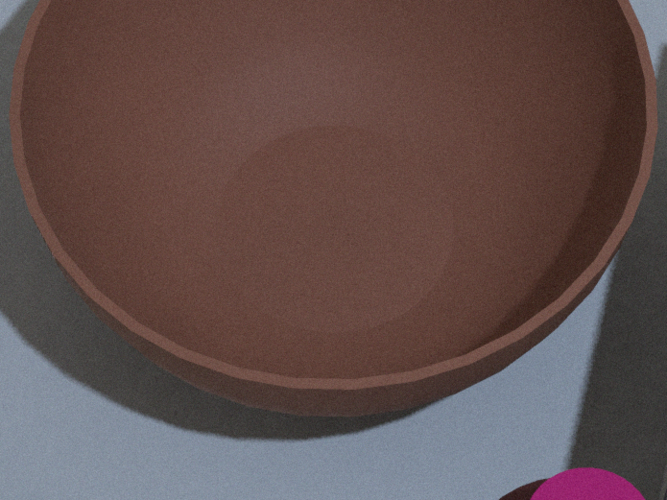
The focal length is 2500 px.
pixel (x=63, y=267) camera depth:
26 inches
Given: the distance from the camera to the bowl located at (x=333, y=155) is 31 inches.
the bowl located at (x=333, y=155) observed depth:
31 inches
